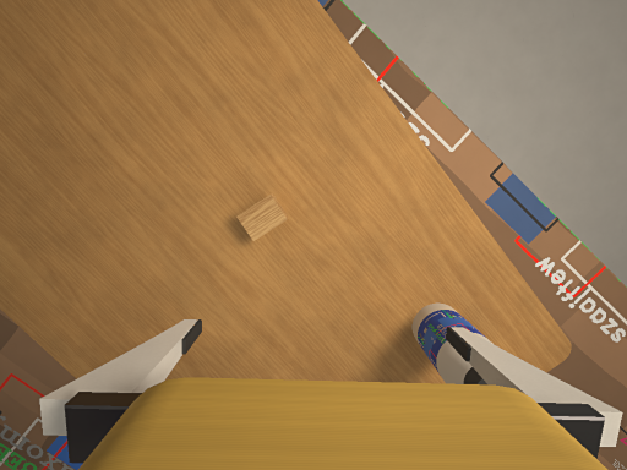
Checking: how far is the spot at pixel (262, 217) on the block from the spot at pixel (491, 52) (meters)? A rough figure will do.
0.92 metres
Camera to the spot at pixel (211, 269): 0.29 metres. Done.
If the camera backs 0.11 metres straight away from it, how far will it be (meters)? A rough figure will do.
0.4 metres
